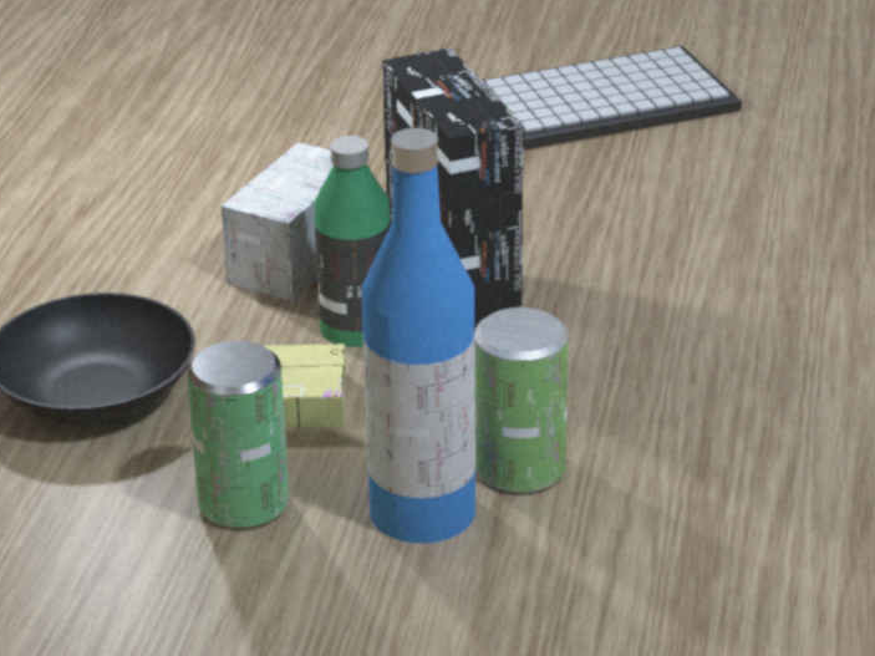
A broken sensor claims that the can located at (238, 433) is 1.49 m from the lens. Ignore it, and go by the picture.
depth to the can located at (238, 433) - 1.51 m
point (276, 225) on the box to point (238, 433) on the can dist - 0.31 m
